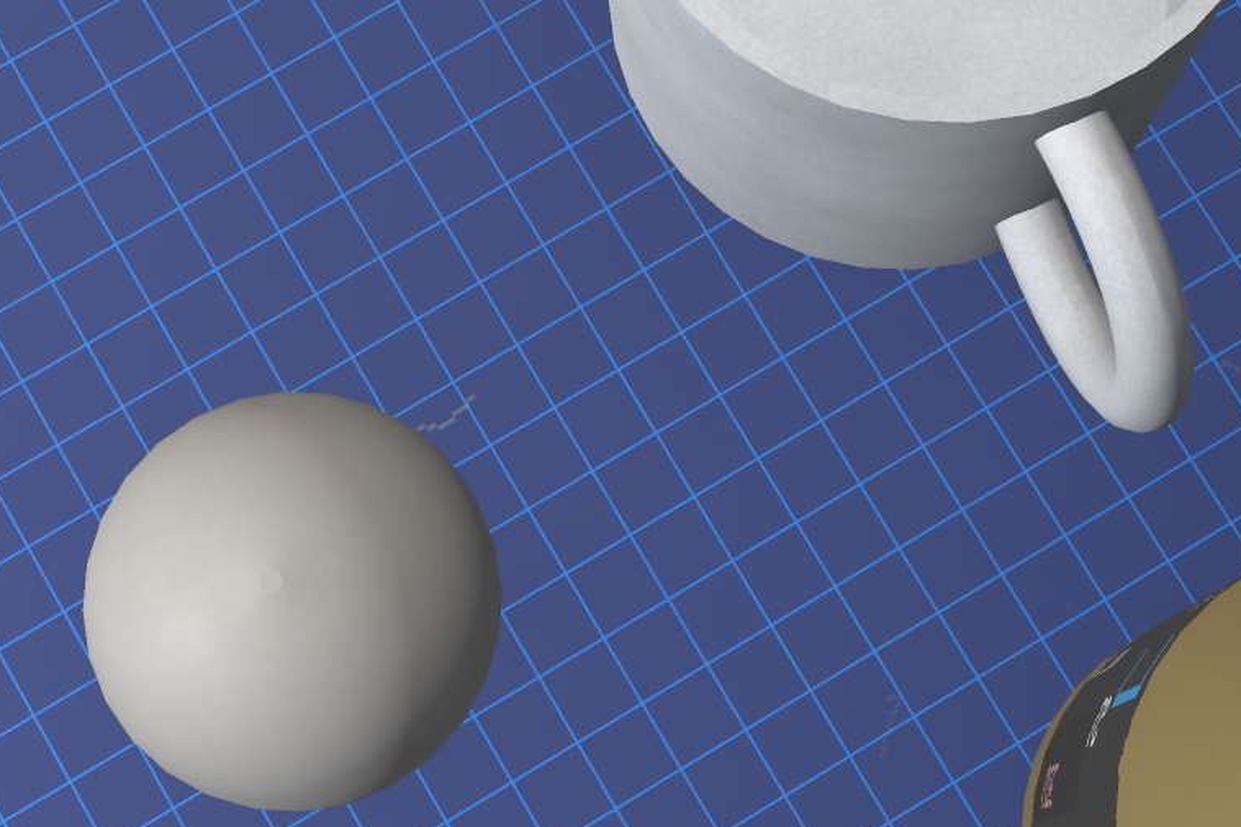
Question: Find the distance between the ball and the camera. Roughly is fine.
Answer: 46 centimetres.

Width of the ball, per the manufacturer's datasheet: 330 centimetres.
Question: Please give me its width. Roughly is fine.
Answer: That 330 centimetres doesn't fit this picture. I'd estimate 6 centimetres.

